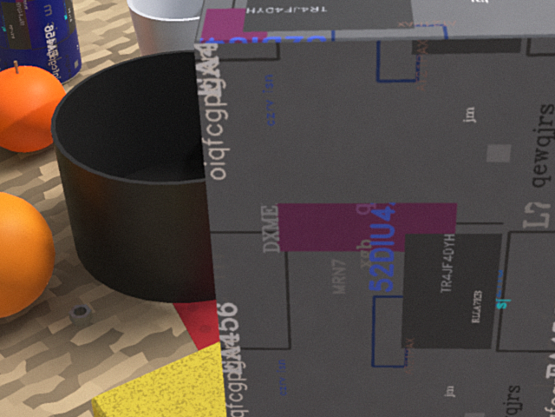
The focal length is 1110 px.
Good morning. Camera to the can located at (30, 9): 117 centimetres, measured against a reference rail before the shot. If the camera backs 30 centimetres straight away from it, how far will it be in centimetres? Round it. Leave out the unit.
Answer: 147
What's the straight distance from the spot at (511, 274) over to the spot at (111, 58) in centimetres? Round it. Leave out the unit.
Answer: 82
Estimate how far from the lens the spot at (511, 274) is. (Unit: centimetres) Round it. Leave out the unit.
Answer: 56
